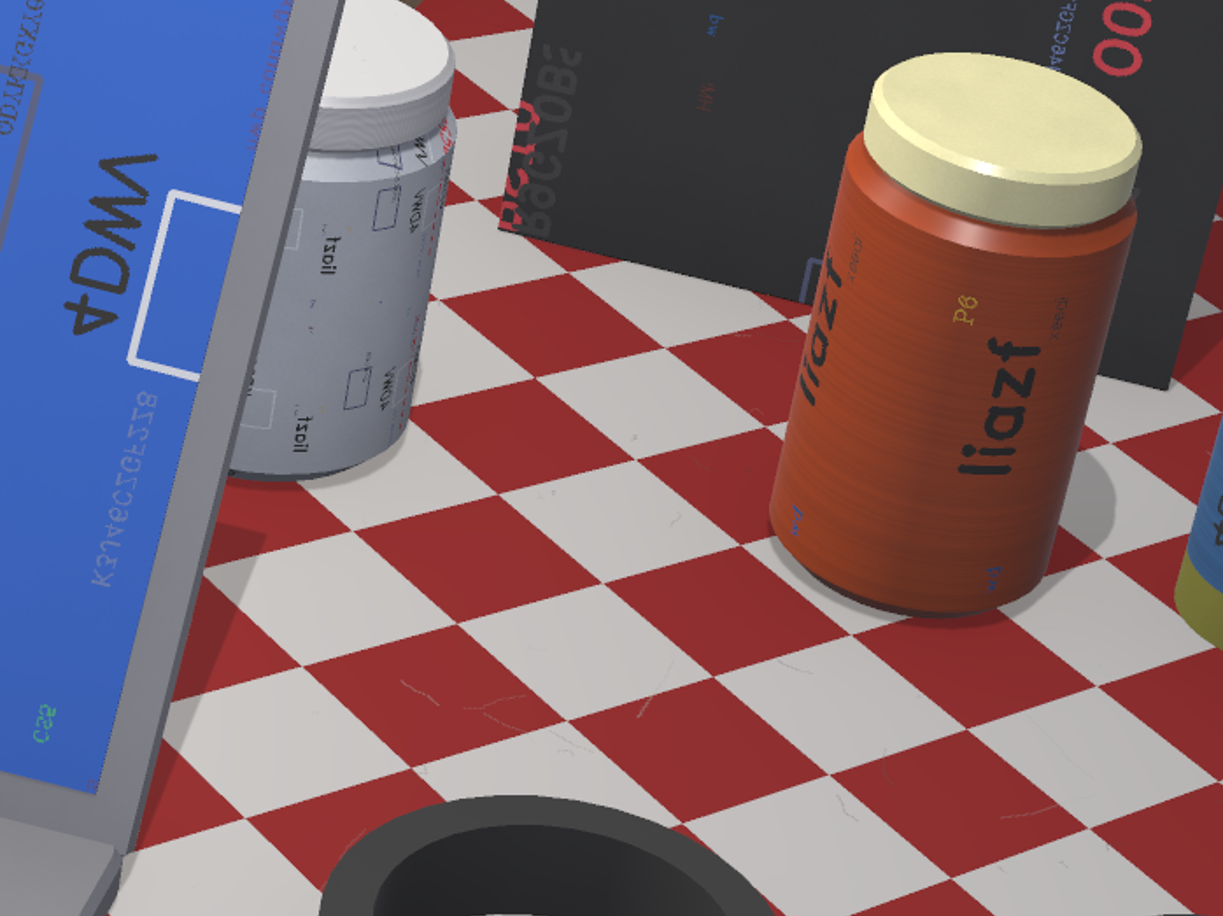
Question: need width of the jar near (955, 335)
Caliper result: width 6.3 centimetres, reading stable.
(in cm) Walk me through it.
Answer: Physical size ≈ 6.3 cm (your figure)
No estimate is needed, so the answer is 6.3 cm.
